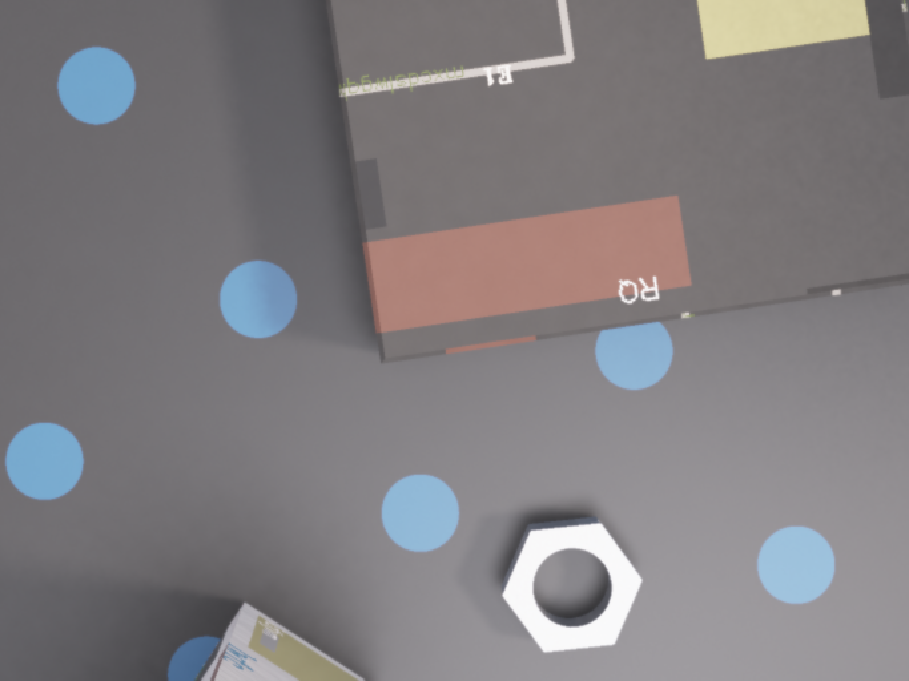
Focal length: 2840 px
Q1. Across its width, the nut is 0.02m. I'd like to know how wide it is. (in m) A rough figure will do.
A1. 0.02m.

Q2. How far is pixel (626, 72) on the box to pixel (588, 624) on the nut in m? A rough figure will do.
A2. 0.09m.

